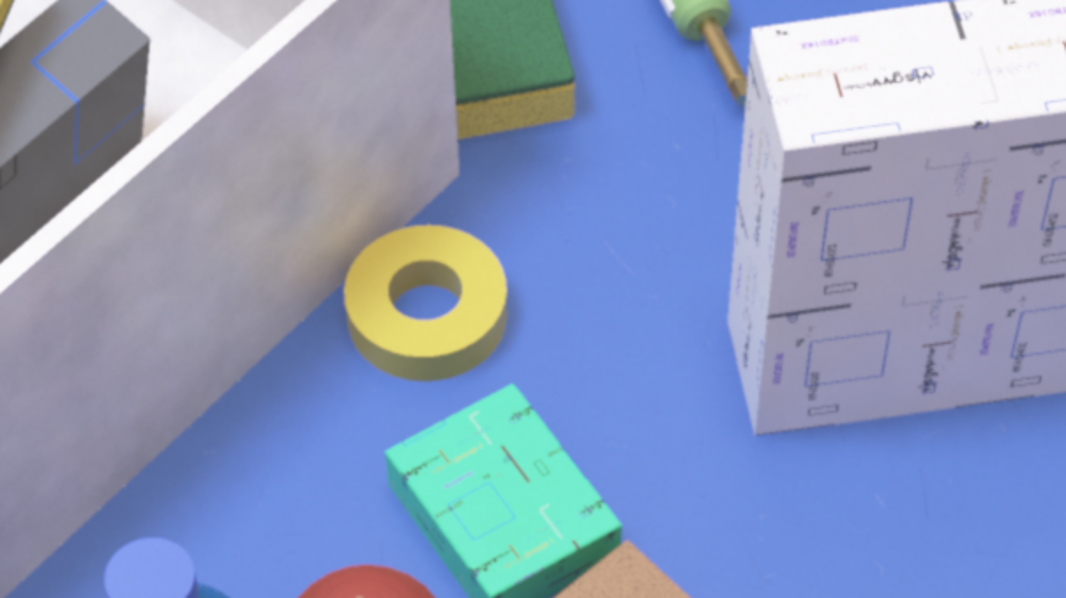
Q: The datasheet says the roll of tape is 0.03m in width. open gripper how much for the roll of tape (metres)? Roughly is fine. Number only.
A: 0.03
